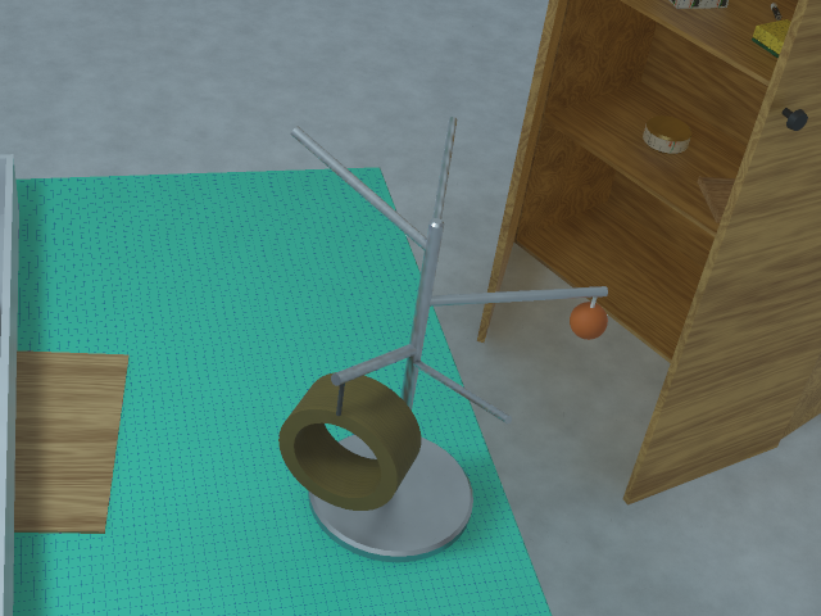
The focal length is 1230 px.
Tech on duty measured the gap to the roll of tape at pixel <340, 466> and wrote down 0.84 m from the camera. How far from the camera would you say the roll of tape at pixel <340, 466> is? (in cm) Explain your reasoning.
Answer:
Depth = 84.0 cm (as stated)
Answer: 84.0 cm
